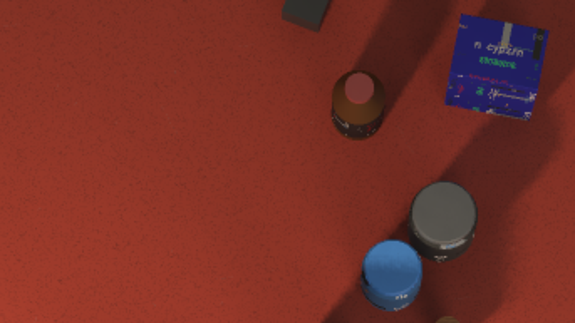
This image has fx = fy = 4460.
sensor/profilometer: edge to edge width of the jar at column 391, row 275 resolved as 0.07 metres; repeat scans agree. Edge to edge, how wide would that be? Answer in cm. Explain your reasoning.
Actual span = 7.0 cm (as stated)
Answer: 7.0 cm
